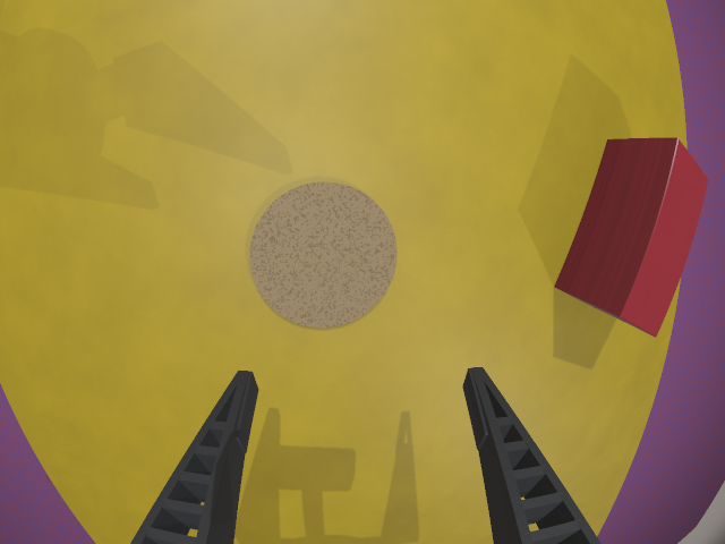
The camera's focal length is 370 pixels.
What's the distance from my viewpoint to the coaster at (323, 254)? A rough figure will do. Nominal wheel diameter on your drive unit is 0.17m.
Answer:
approximately 0.22m
